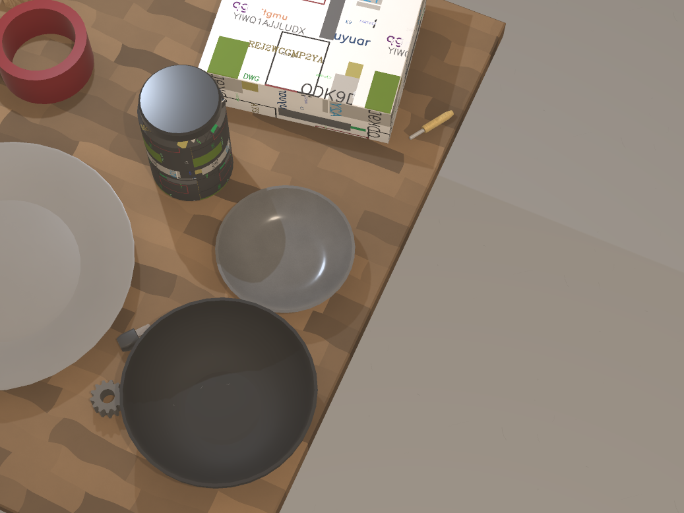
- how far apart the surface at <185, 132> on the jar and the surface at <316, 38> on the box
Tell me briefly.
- Approximately 21 centimeters.
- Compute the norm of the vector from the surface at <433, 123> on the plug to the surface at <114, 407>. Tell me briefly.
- roughly 44 centimeters
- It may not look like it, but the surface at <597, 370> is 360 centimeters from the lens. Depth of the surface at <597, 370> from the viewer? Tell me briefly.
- It's 360 centimeters.
